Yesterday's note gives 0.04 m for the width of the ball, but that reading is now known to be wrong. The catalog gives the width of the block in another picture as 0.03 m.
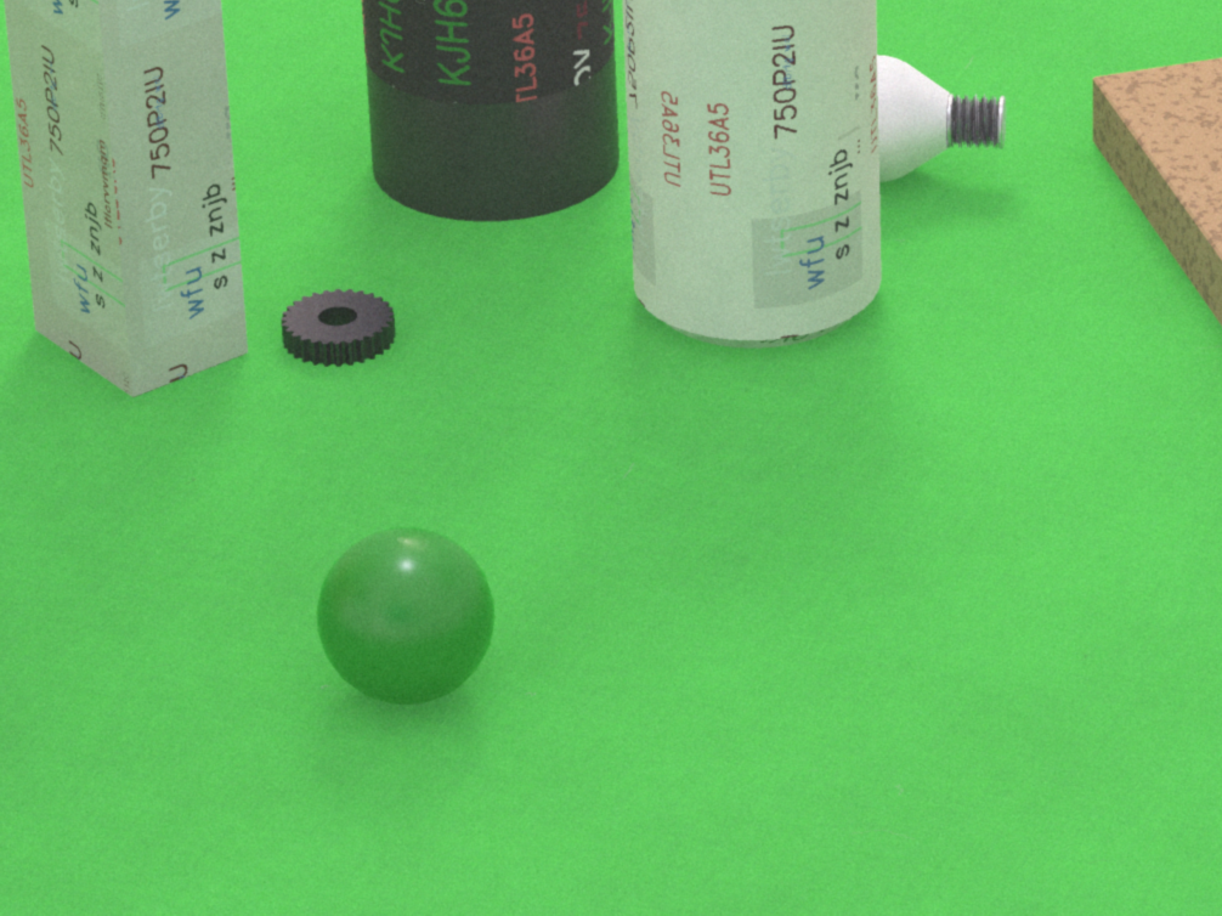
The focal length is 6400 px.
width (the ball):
0.05 m
